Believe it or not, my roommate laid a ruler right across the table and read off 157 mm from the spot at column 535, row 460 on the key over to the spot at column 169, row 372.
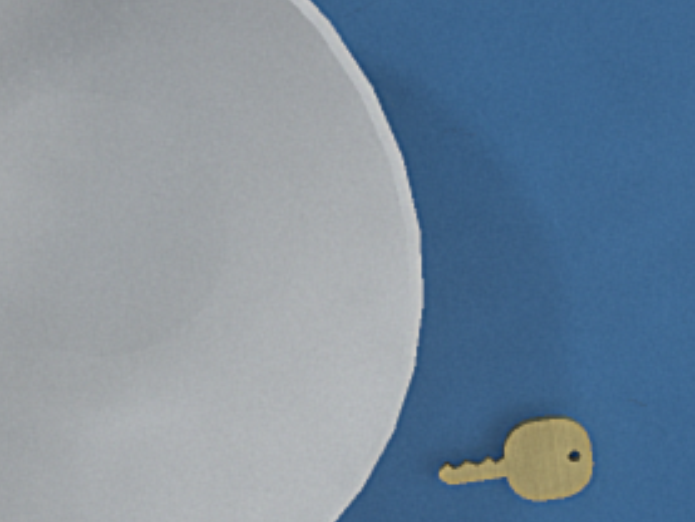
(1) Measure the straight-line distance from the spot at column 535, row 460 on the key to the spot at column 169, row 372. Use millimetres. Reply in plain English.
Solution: I get 157 mm.
